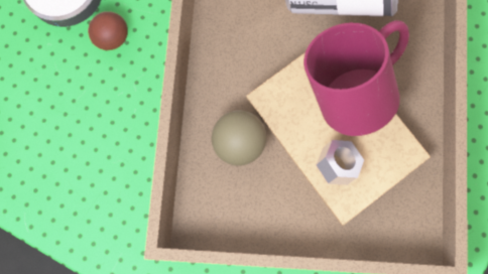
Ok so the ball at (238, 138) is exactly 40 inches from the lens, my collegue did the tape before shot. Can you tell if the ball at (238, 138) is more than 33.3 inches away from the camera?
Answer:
Yep.
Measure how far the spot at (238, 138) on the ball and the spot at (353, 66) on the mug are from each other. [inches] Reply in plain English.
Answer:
I get 7.4 inches.
